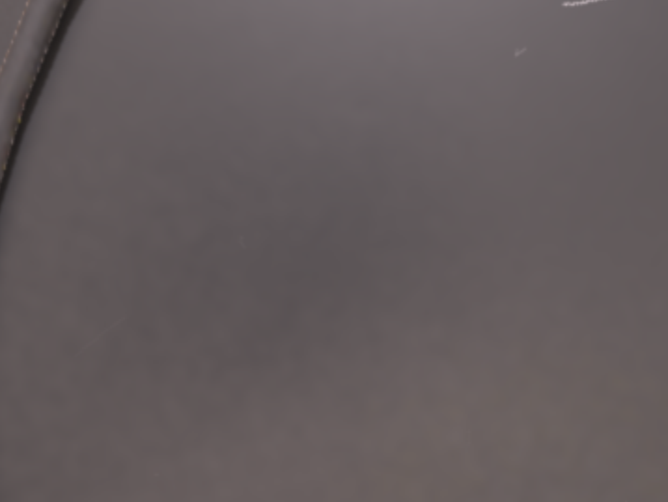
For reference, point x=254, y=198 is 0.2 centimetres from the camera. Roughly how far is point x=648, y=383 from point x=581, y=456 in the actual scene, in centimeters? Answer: 2.5 centimetres.
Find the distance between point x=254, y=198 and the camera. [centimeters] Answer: About 13 centimetres, going by the photo. Is 0.2 centimetres a typo?
